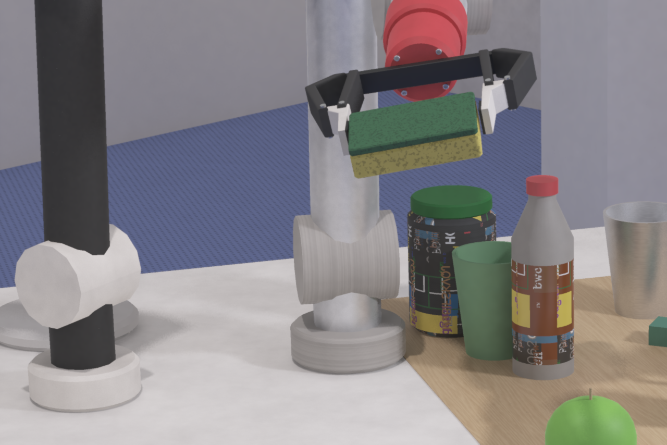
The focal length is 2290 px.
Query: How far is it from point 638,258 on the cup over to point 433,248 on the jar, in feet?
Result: 0.7 feet
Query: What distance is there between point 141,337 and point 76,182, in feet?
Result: 1 foot
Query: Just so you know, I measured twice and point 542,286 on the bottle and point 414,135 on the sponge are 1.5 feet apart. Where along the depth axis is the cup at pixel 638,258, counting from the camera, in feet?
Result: 7.4 feet
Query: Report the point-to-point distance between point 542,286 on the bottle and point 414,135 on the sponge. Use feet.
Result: 1.5 feet
